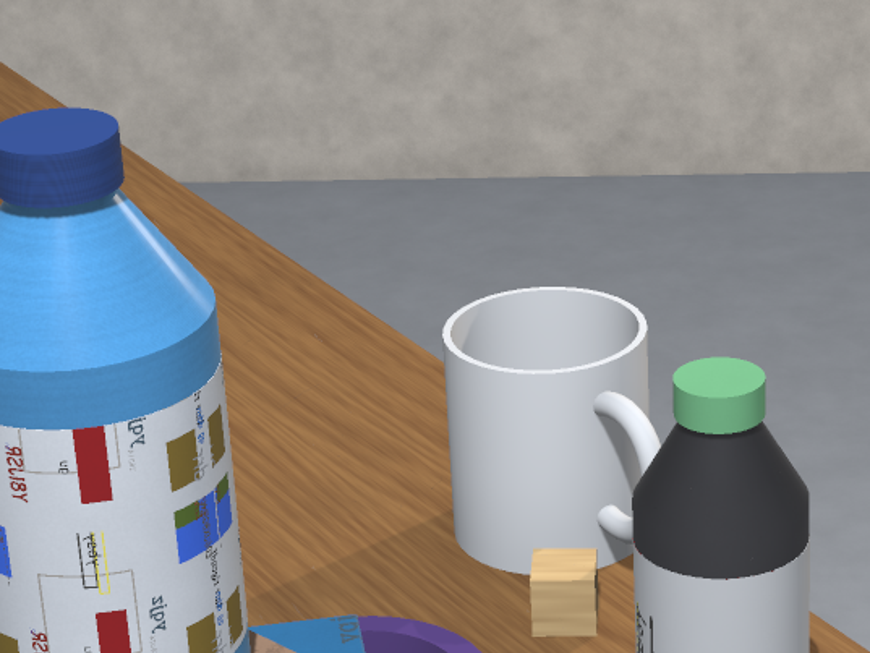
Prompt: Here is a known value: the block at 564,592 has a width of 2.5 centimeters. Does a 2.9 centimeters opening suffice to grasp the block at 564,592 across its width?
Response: Yes

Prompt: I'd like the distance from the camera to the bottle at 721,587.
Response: 94.4 centimeters

